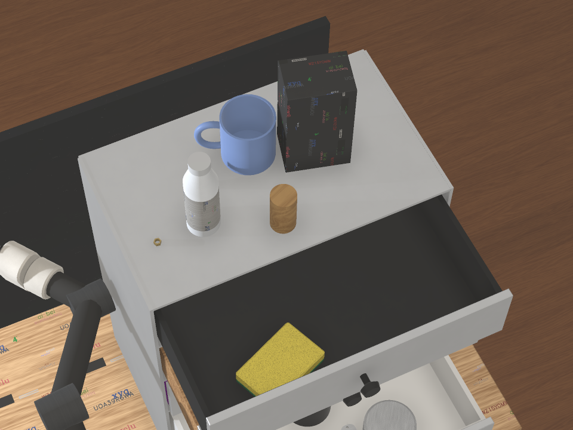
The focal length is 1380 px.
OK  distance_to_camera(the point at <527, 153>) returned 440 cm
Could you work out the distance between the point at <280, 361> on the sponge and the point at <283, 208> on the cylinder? In the real scene, the point at <280, 361> on the sponge and the point at <283, 208> on the cylinder are separated by 25 cm, point to point.
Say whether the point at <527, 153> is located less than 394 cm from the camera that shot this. no
